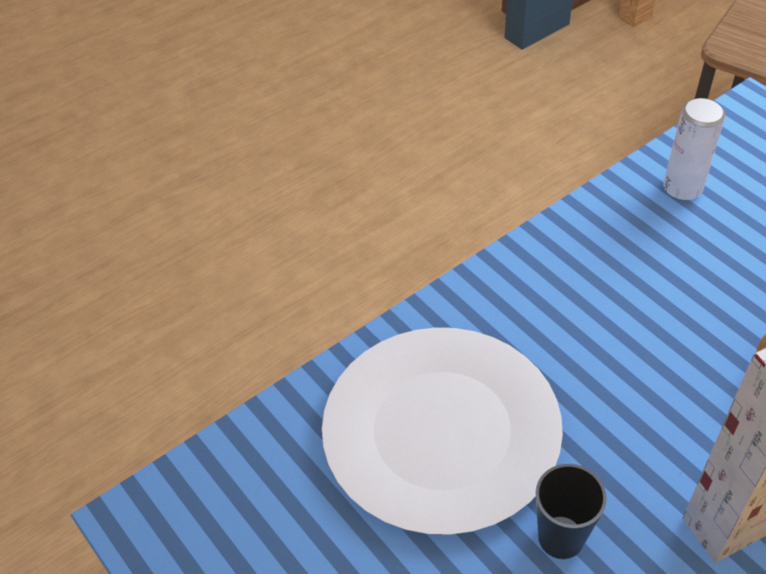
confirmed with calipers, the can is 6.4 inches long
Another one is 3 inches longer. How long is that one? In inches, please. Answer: 9.4 inches.
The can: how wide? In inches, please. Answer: ~2.4 inches.
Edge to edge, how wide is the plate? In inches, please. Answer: ~11.9 inches.
